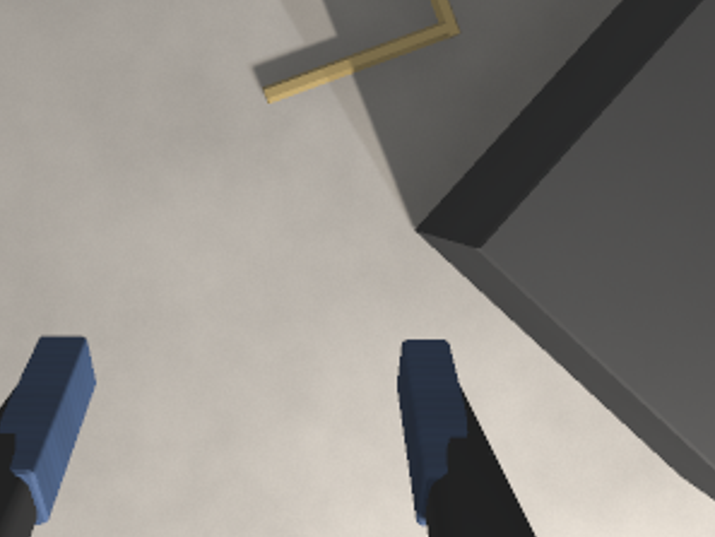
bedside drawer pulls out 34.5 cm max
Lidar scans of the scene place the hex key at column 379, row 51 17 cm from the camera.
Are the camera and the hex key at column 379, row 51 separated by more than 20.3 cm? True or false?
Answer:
False.
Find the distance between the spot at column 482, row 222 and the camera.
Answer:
13.3 cm from the camera.
